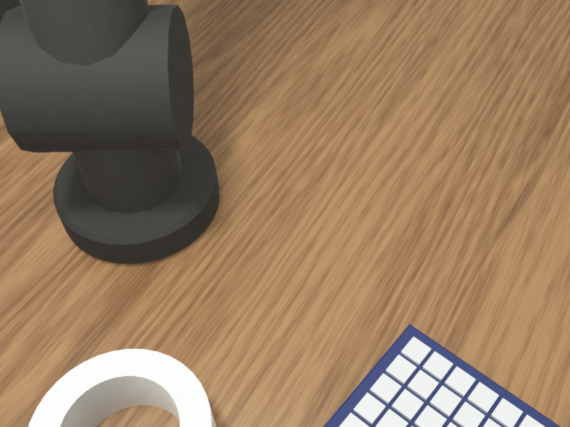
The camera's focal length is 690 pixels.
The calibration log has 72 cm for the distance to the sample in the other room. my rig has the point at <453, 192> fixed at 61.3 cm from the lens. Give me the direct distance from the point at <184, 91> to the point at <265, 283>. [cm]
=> 16.5 cm.
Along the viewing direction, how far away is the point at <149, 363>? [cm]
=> 46.8 cm.
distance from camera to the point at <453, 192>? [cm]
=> 61.3 cm.
